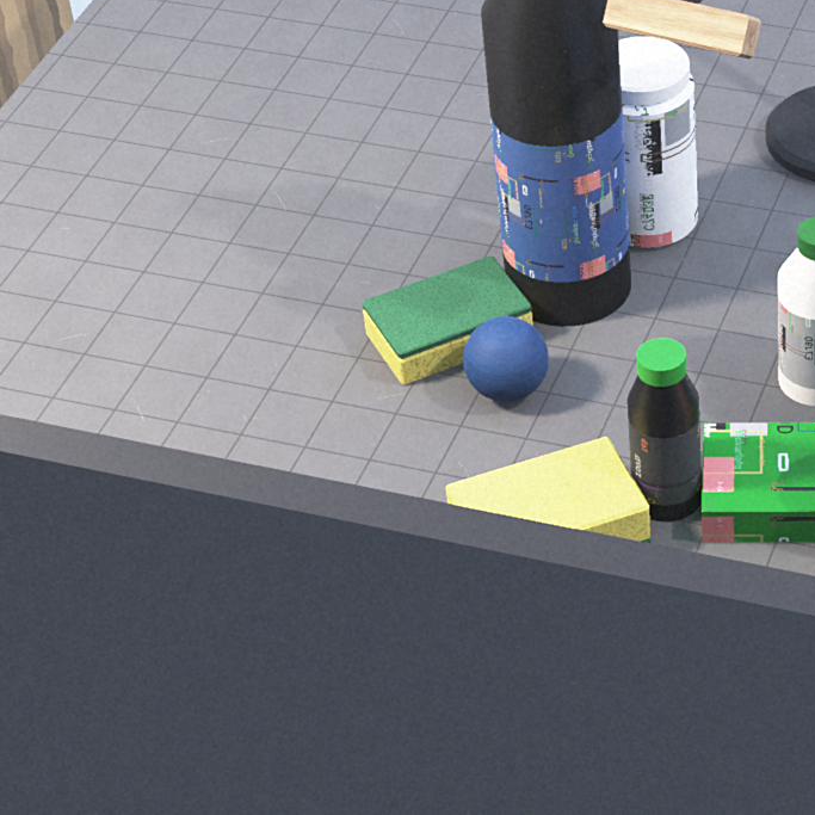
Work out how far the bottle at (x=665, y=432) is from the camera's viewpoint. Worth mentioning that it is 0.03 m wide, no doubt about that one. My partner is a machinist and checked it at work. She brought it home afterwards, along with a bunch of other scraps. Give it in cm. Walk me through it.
Real size = 3.0 cm (given)
Endpoints: (629, 431), (700, 429)
Size in pixels = sqrt((700 - 629)^2 + (431 - 429)^2) = 71 px
Focal length ≈ 2600 px
Depth = focal length * real size / size in pixels = 2600 * 3.0 / 71 = 109.9 cm
